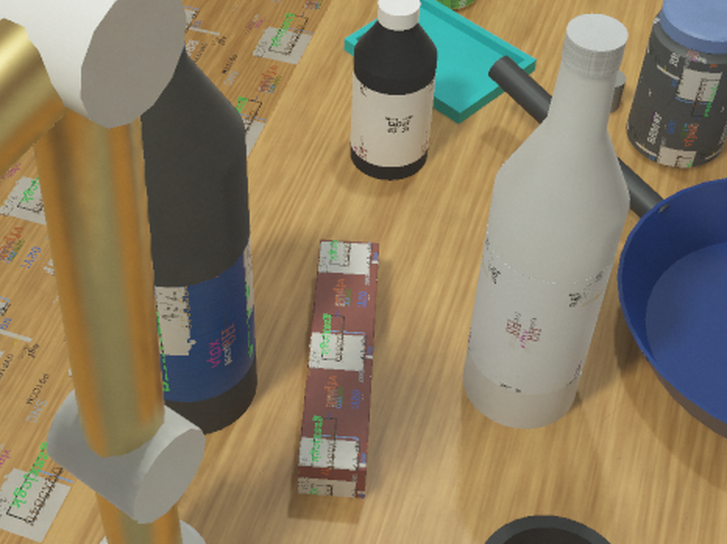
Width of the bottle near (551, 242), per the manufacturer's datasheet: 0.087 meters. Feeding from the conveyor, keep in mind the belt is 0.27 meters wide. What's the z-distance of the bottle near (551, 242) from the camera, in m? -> 0.799
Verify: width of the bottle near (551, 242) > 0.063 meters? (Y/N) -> Y.
